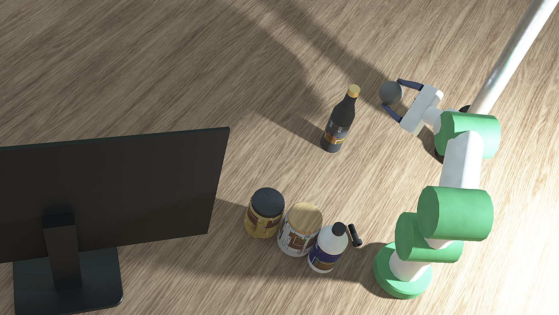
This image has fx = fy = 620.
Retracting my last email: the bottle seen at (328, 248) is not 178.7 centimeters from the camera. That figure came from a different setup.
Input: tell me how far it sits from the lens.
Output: roughly 140.3 centimeters
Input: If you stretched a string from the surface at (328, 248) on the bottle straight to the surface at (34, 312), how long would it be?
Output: roughly 64 centimeters
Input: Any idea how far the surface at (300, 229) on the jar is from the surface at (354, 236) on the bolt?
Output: roughly 20.2 centimeters
